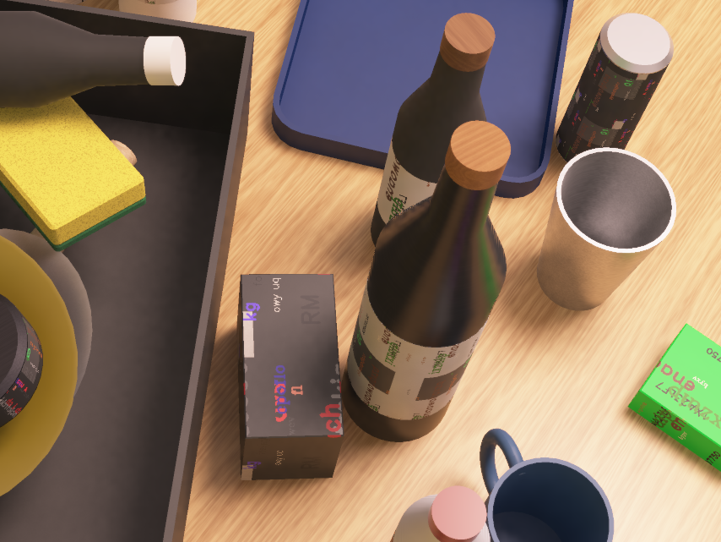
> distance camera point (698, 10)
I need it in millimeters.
1107 millimeters
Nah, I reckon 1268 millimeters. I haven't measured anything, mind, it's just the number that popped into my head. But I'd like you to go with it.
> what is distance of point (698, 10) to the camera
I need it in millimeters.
1107 millimeters
